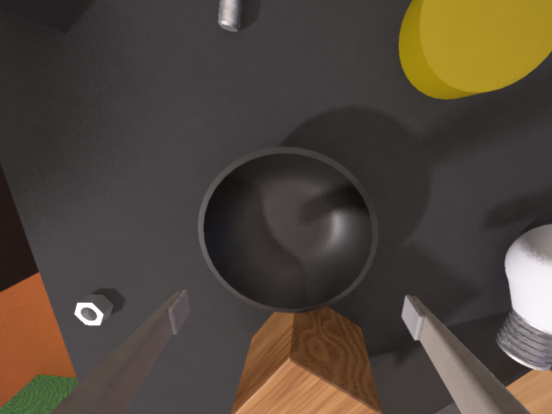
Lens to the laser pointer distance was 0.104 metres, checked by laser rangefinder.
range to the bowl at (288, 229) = 0.153 metres
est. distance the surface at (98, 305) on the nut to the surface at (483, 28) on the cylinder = 0.273 metres
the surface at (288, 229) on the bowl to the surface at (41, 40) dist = 0.17 metres
